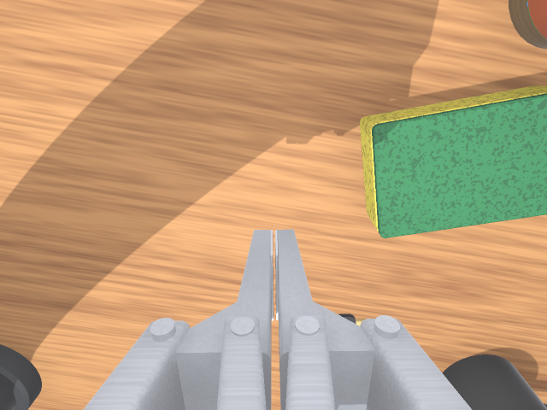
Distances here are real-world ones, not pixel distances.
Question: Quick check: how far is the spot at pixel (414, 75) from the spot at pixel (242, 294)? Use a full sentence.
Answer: Measured in 3D, the distance from the spot at pixel (414, 75) to the spot at pixel (242, 294) is 18.7 centimetres.

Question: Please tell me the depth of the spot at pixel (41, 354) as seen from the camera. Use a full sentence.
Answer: The spot at pixel (41, 354) sits 30 centimetres from the camera.

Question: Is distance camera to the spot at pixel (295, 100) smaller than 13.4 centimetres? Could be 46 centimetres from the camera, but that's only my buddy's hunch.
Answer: no

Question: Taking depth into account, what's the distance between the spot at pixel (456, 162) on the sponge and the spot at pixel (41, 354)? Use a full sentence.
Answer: Measured in 3D, the distance from the spot at pixel (456, 162) on the sponge to the spot at pixel (41, 354) is 38.3 centimetres.

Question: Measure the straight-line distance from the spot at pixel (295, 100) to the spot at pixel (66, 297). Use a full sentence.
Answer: The 3D distance between the spot at pixel (295, 100) and the spot at pixel (66, 297) comes to 25.2 centimetres.

